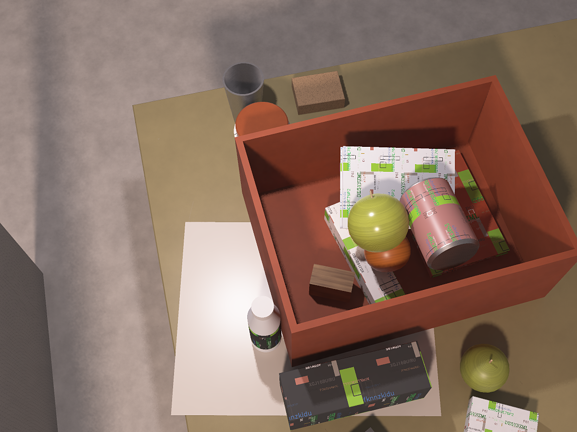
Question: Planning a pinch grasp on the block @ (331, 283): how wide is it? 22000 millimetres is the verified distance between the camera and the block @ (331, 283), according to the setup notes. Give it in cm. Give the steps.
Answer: 22000 millimetres can't be right, so I'll go by the picture.
Distance from the camera ≈ 106.6 cm
Edges: (311, 278), (352, 287)
Span in pixels = √((352 − 311)² + (287 − 278)²) = 42 px
Focal length ≈ 730 px
Actual span = distance from the camera × span in pixels / focal length = 106.6 × 42 / 730 = 6.1 cm
